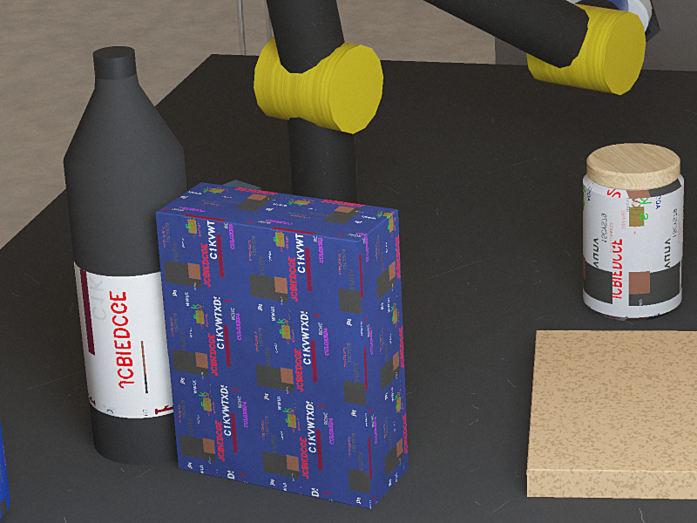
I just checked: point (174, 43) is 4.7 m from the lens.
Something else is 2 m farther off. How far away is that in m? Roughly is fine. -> Going by the figure you gave, it's 6.7 m.
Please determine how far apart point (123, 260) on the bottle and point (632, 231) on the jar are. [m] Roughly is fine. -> I get 0.5 m.
